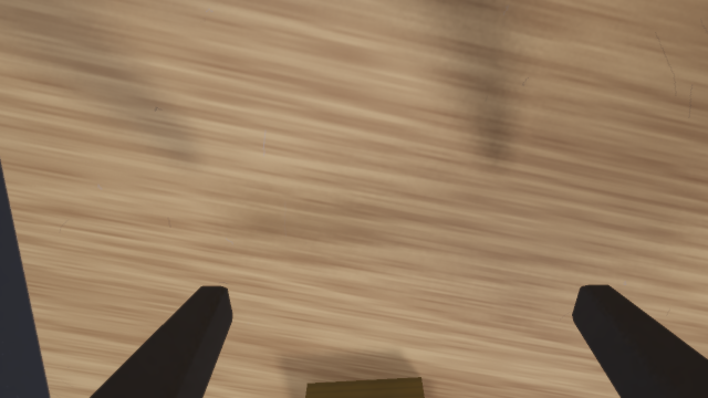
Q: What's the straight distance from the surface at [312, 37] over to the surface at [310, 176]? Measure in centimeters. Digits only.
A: 4.5
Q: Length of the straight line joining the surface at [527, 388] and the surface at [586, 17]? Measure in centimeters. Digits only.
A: 15.7
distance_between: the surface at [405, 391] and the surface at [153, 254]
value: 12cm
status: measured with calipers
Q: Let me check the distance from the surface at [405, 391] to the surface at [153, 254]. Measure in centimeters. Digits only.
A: 12
